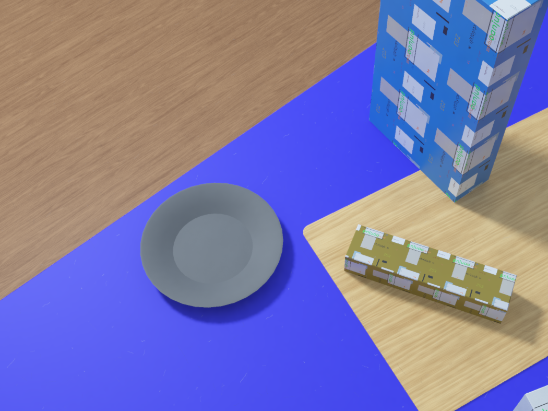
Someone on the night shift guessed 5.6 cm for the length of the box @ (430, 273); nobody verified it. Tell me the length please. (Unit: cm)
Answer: ~19.3 cm
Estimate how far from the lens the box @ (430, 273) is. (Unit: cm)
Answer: ~87.1 cm
